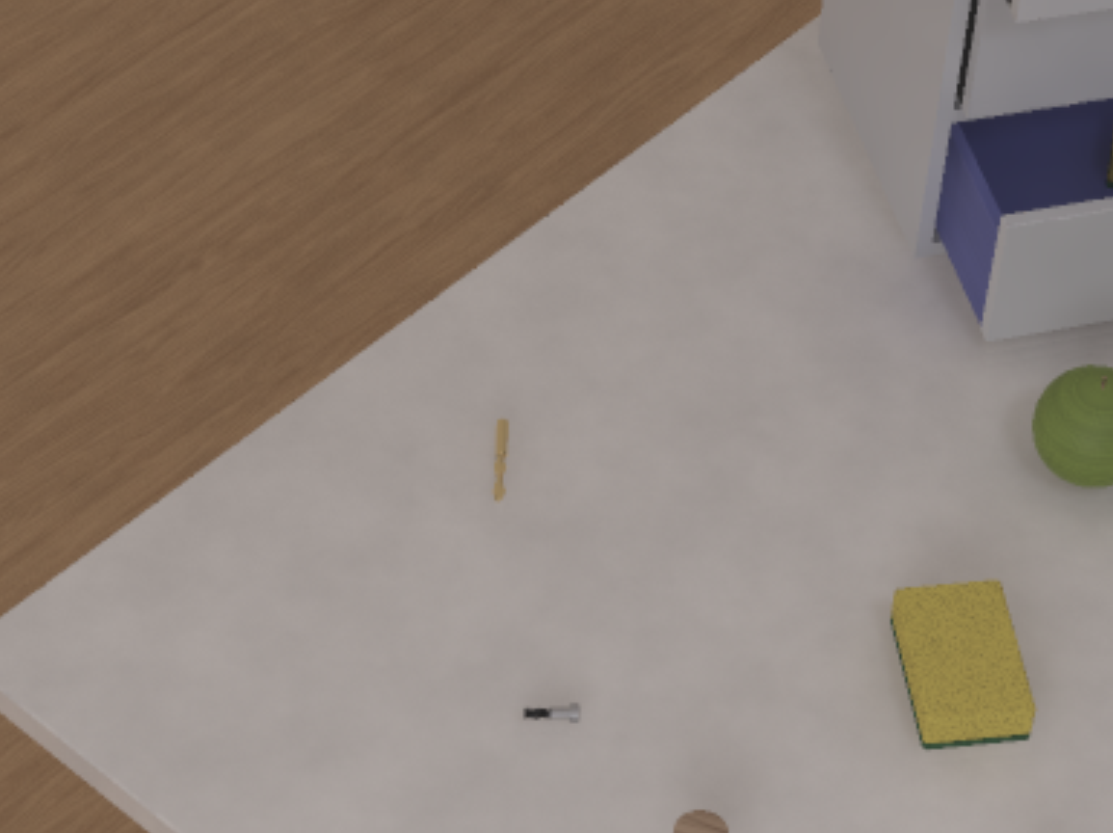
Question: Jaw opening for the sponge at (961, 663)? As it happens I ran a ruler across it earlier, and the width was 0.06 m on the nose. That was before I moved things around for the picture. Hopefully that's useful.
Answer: 0.06 m

